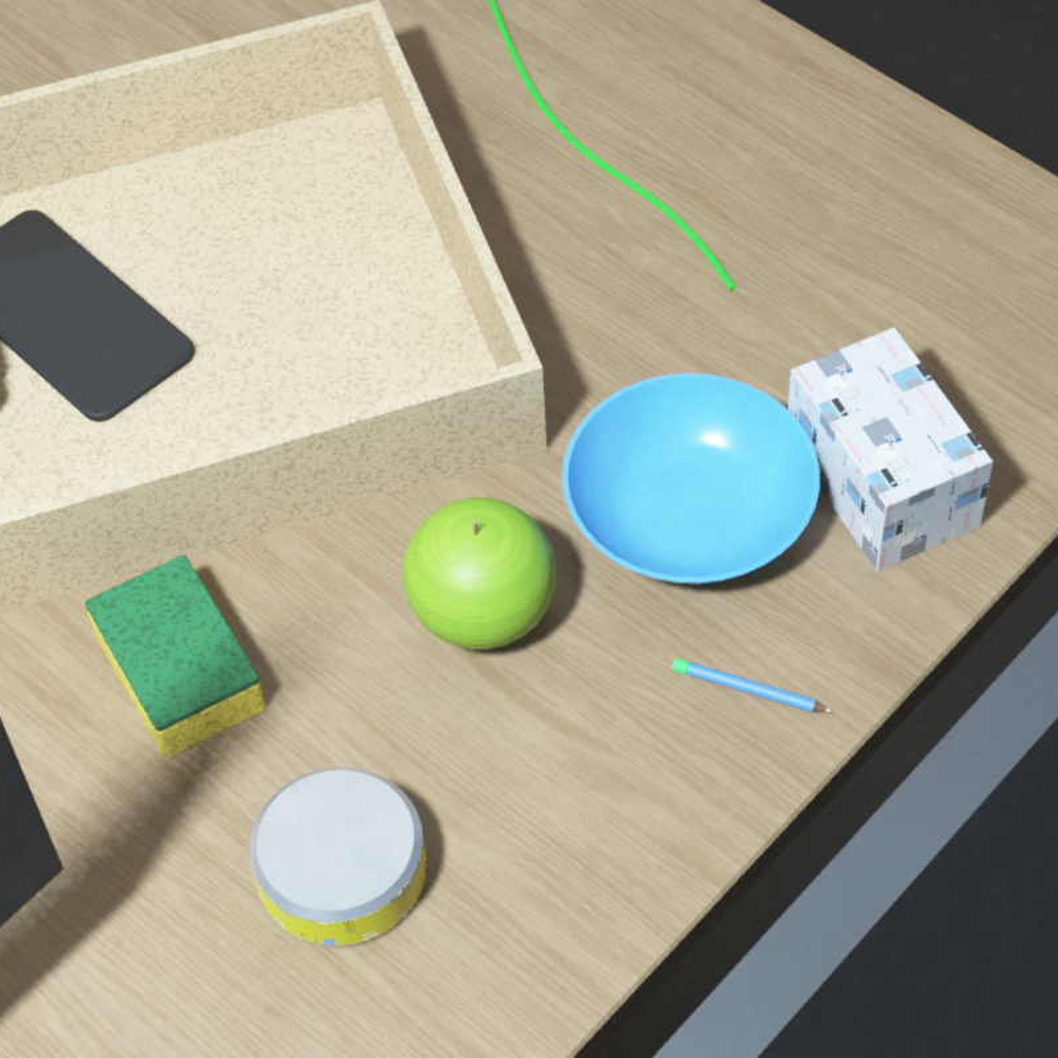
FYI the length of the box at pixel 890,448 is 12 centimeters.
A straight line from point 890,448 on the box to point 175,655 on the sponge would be 40 centimeters long.
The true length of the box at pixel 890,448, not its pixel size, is 12 centimeters.
